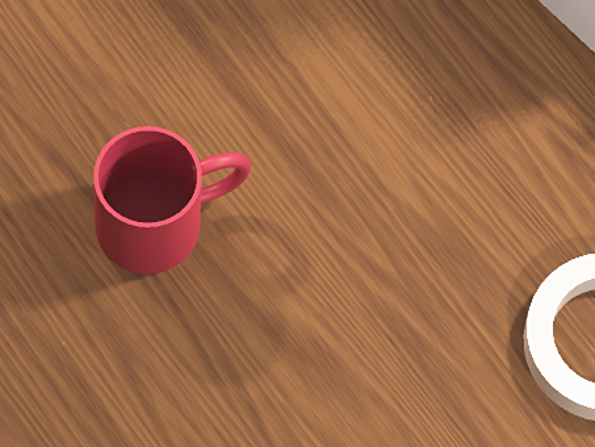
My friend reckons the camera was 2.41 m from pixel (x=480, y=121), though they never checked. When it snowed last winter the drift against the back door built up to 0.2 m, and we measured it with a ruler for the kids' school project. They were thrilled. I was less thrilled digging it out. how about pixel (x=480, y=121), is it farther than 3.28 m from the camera No.
